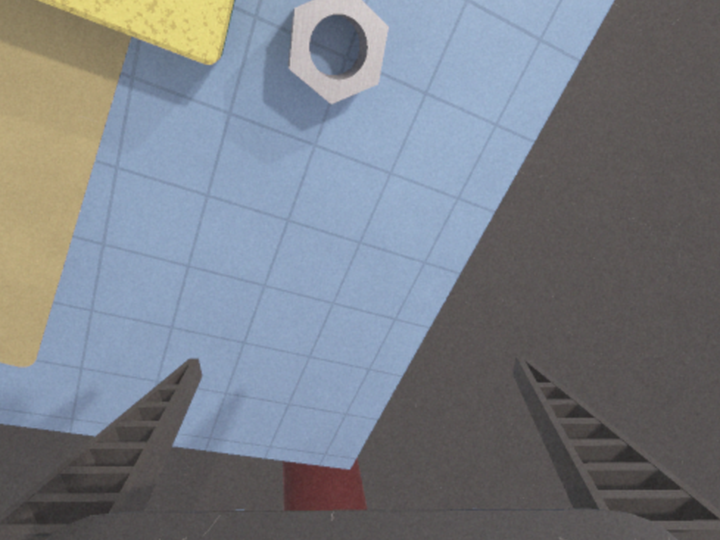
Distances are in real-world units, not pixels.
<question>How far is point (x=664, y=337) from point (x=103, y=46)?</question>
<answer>1703 millimetres</answer>
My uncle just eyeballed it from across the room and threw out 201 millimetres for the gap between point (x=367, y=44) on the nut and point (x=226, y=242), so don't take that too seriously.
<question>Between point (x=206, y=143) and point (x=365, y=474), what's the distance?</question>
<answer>1526 millimetres</answer>
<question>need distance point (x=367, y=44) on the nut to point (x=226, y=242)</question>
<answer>121 millimetres</answer>
